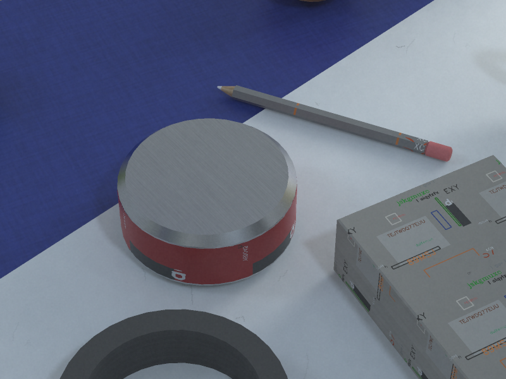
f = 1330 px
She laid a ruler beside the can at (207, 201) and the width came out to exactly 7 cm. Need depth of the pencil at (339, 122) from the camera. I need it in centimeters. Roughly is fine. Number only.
59

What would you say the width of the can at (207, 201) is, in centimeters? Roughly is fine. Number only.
7

